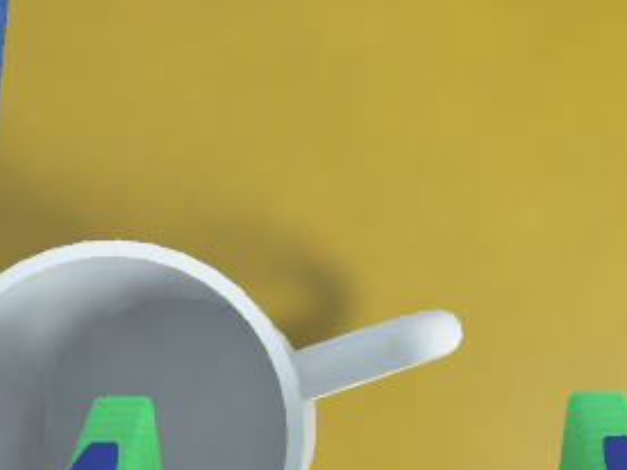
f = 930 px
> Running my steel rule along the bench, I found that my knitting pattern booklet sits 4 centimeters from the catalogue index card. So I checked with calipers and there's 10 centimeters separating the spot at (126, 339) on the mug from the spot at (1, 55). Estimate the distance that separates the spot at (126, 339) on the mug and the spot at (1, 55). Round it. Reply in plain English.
10 centimeters
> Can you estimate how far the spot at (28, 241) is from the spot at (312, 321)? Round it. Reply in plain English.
It comes to 9 centimeters.
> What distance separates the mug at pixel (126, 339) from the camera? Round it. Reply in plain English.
28 centimeters.
